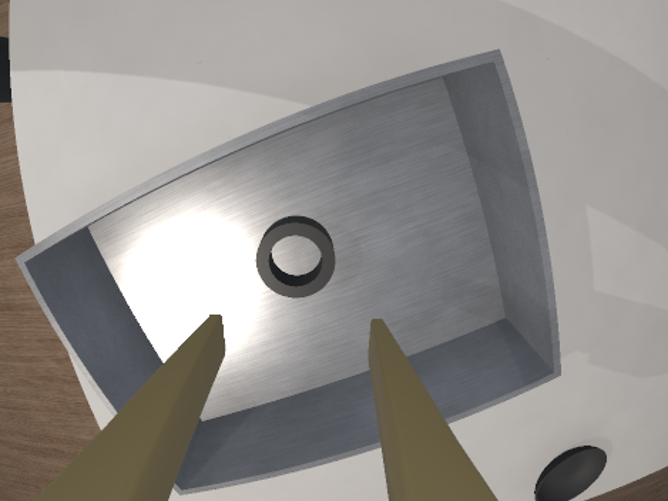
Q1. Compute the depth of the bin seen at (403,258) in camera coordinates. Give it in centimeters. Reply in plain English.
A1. Close to 26.1 centimeters.

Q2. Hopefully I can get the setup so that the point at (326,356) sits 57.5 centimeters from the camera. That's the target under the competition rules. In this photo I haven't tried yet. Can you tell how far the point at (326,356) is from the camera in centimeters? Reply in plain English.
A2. It's roughly 28.1 centimeters from the lens.

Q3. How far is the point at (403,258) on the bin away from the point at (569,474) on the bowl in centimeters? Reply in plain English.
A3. It's about 34.1 centimeters.

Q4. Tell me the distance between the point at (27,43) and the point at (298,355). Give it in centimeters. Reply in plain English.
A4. Somewhere around 30.4 centimeters.

